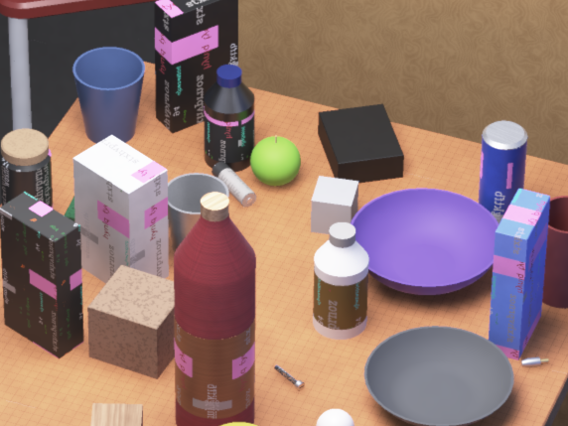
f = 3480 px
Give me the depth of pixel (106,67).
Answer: 14 feet
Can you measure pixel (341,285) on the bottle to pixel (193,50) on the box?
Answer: 1.4 feet
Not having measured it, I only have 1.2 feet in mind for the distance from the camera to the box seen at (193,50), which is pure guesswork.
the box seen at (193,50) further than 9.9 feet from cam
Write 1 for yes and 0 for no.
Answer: 1
